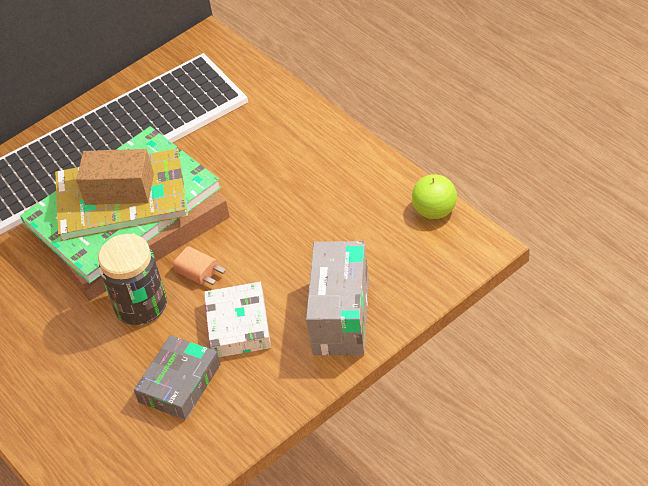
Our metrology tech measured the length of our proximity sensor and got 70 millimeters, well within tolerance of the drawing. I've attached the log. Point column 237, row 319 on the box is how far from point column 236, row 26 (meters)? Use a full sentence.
The straight-line distance between point column 237, row 319 on the box and point column 236, row 26 is 1.48 metres.
